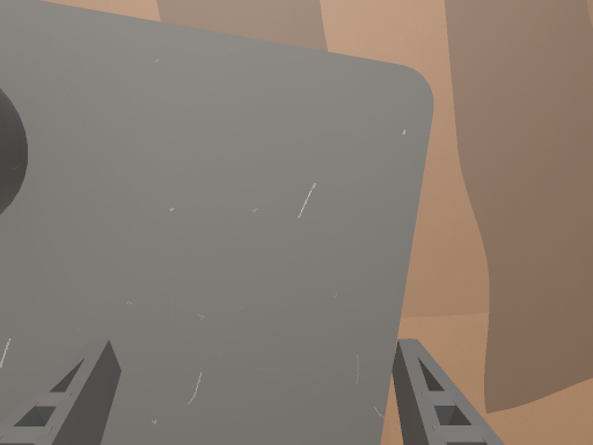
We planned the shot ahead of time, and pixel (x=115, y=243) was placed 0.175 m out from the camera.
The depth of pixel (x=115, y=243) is 0.175 m.
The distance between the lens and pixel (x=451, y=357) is 0.199 m.
